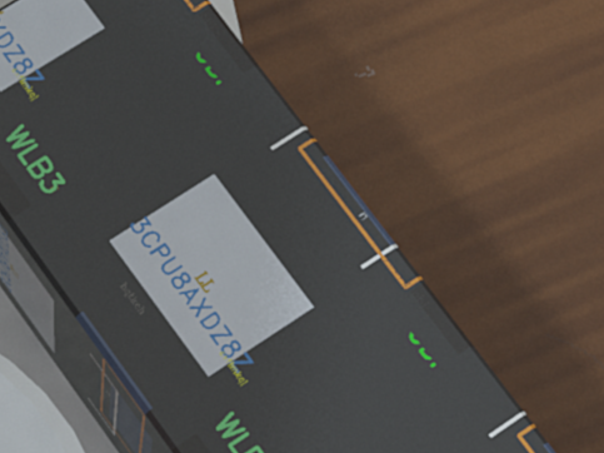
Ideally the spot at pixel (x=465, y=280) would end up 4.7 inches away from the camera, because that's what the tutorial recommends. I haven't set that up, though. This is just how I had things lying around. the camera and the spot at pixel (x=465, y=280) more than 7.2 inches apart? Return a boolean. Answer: true
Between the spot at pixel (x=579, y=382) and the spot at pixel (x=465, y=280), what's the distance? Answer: 0.9 inches
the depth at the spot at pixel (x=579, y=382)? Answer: 14.9 inches
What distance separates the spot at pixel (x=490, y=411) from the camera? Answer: 13.2 inches
